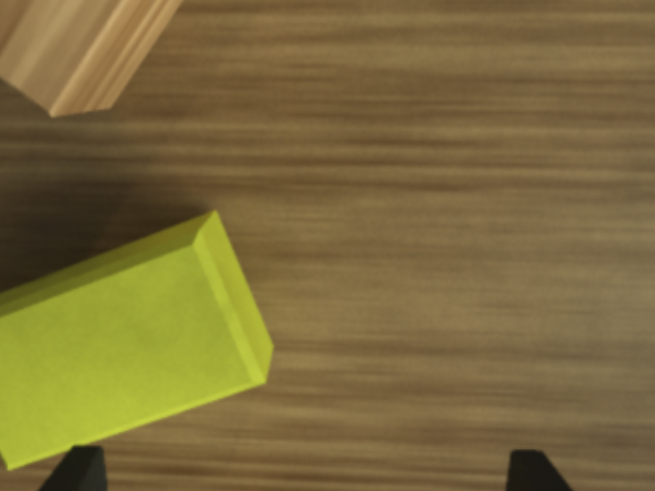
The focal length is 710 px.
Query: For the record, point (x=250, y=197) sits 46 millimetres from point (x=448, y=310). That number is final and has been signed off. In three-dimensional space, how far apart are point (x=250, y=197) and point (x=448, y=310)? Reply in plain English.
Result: Based on your figure, 46 millimetres.
